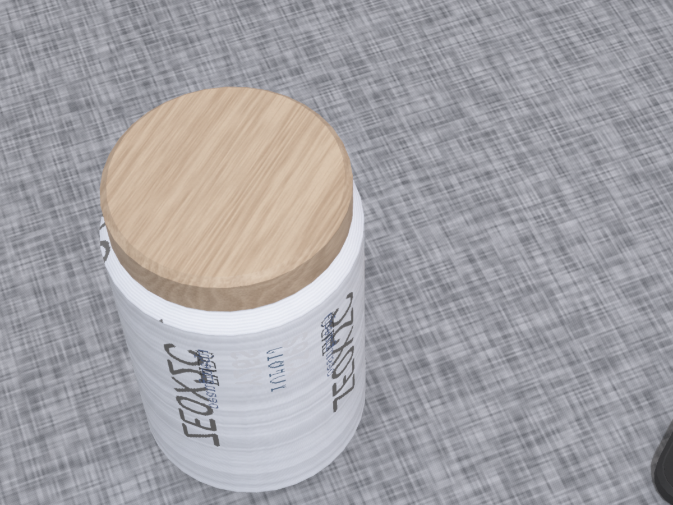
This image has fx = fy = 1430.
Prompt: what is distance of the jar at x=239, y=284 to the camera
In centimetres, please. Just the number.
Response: 35.5

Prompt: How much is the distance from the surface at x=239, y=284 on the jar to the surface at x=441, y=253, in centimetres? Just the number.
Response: 16

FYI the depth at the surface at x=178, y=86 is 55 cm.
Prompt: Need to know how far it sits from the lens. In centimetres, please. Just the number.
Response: 55

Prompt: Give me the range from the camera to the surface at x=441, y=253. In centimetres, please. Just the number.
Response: 50.3

